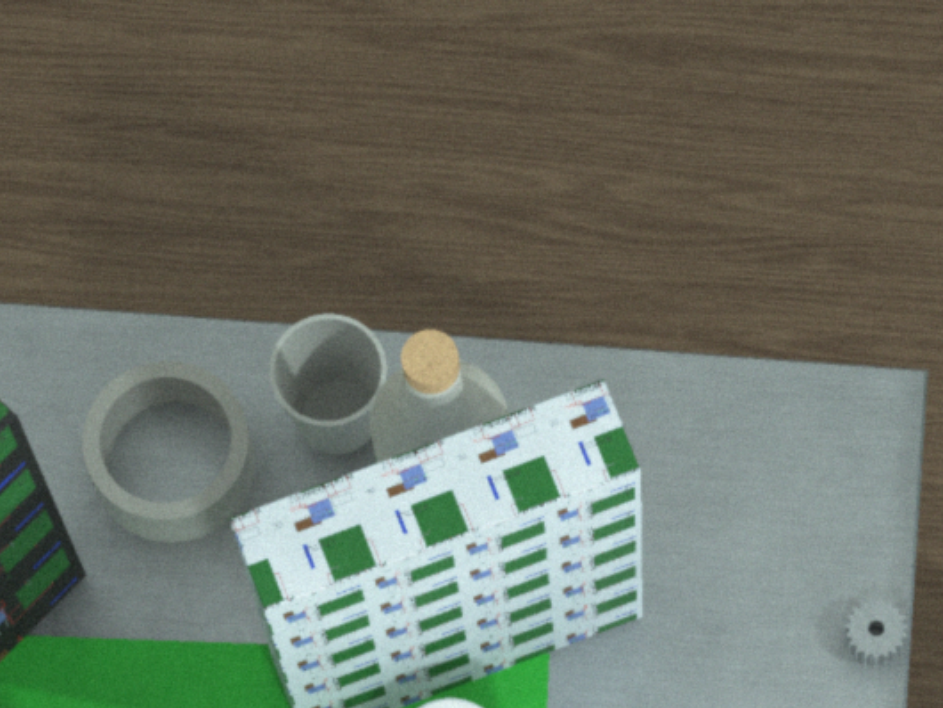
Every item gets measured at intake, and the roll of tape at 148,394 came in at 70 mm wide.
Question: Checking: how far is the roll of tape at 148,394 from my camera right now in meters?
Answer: 2.07m

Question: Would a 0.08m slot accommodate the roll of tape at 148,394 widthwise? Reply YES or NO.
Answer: YES

